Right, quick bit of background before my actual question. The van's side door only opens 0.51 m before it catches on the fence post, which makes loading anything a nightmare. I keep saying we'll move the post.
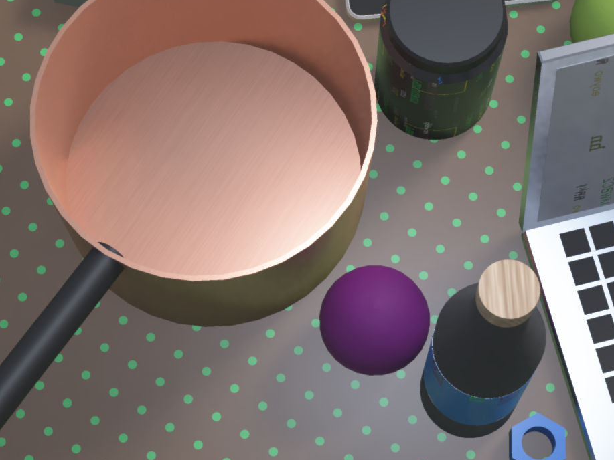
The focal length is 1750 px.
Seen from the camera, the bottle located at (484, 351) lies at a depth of 0.909 m.
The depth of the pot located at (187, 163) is 1.117 m.
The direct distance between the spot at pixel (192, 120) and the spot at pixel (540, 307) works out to 0.251 m.
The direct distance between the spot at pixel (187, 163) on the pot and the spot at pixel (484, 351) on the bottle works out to 0.288 m.
